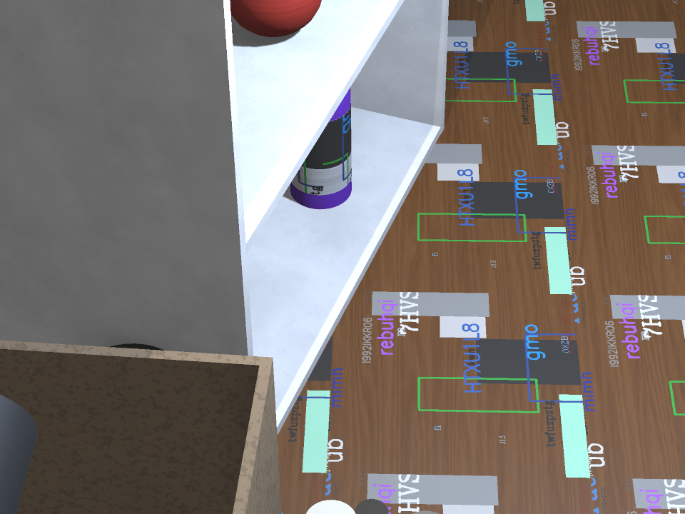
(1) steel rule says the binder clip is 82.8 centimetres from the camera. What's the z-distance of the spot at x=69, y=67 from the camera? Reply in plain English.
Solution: In camera coordinates, the spot at x=69, y=67 has a depth of 97.5 centimetres.
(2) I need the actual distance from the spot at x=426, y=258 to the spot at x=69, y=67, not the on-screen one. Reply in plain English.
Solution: The vector from the spot at x=426, y=258 to the spot at x=69, y=67 has a length of 42.9 centimetres.
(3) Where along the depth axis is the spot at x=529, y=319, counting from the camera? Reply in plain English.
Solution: The z-distance from the camera to the spot at x=529, y=319 is 127.4 centimetres.
